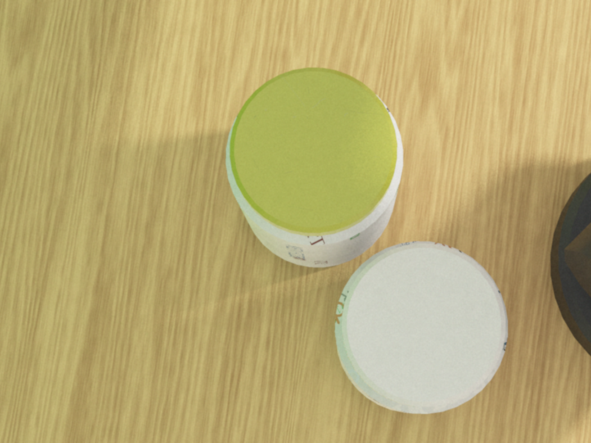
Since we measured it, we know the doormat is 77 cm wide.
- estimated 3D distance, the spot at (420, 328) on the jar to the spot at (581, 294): 10.9 cm
